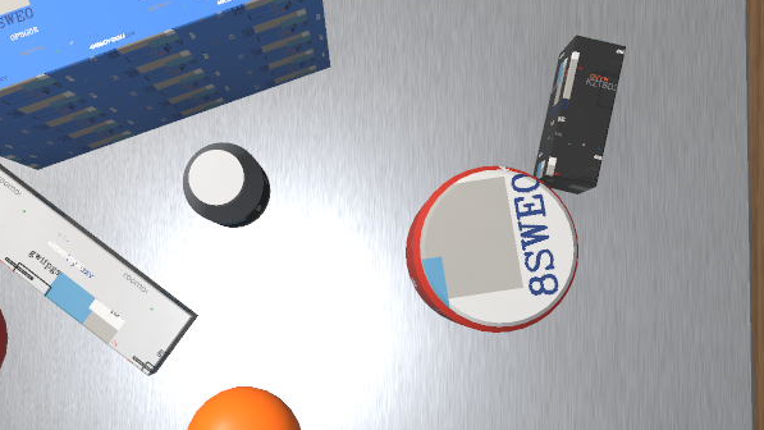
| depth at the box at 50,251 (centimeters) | 85.8 |
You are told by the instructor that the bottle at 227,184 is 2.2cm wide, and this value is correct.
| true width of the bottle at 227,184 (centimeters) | 2.2 |
